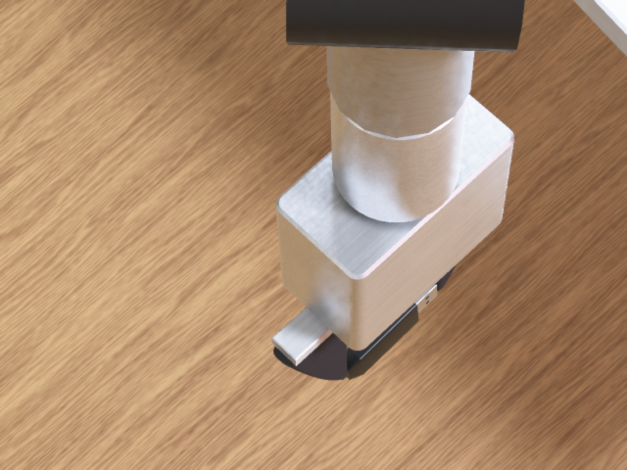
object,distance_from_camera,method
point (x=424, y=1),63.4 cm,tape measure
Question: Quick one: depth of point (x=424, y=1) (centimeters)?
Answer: 63.4 cm

